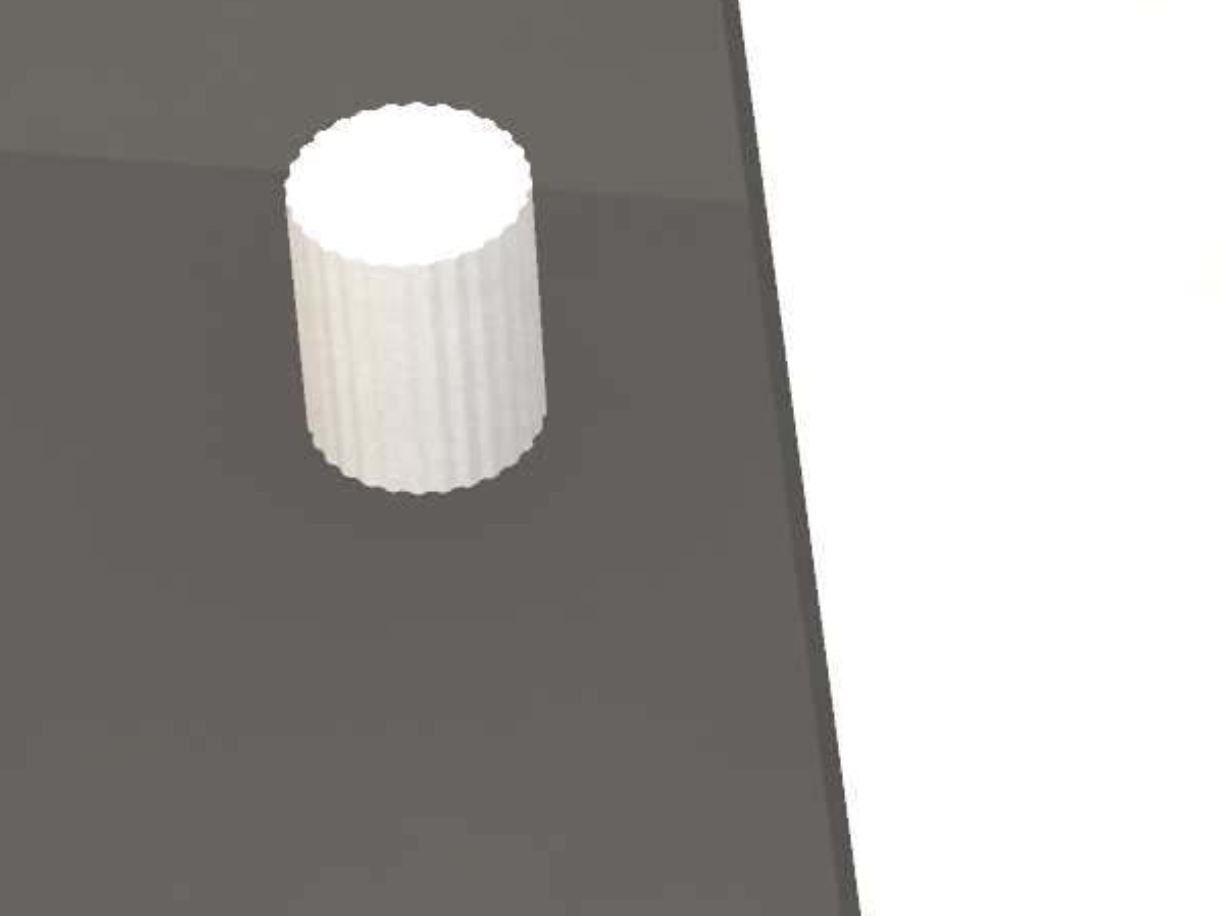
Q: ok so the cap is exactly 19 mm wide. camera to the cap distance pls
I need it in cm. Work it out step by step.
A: Physical size ≈ 1.9 cm (from the question)
Edges: (297, 307), (537, 290)
Size in pixels = √((537 − 297)² + (307 − 290)²) = 241 px
Focal length ≈ 6790 px
Distance = focal length × physical size ÷ size in pixels = 6790 × 1.9 ÷ 241 = 53.5 cm
